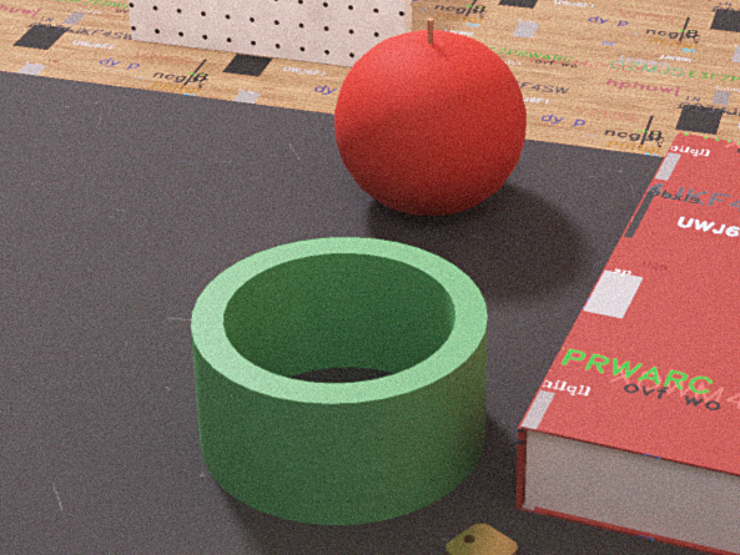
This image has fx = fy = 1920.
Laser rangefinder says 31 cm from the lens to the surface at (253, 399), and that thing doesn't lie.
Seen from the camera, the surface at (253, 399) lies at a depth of 31 cm.
